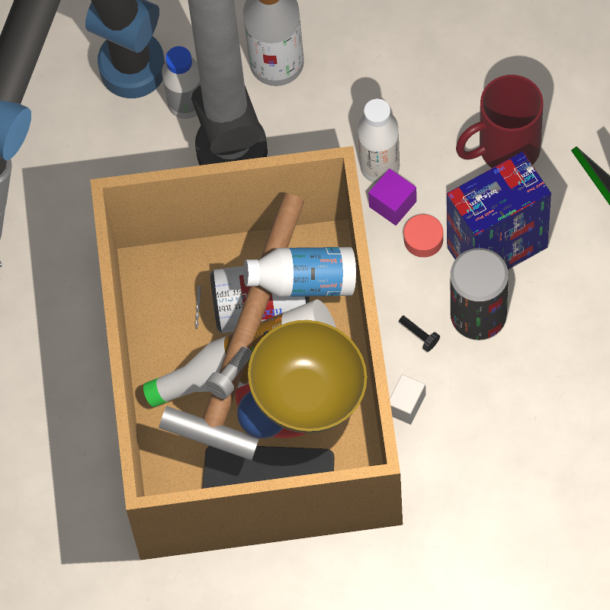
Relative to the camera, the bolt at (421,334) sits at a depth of 3.72 m.
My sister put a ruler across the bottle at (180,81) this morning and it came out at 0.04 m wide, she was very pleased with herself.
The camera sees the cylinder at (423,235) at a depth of 3.65 m.
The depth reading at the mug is 3.73 m.
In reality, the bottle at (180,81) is 0.04 m wide.
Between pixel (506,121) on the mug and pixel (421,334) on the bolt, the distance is 0.29 m.
